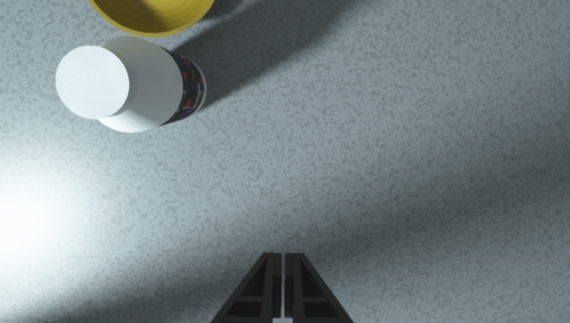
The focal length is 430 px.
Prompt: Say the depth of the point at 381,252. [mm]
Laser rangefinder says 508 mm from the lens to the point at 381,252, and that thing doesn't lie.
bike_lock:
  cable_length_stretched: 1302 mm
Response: 508 mm

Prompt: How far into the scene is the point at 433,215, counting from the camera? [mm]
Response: 504 mm

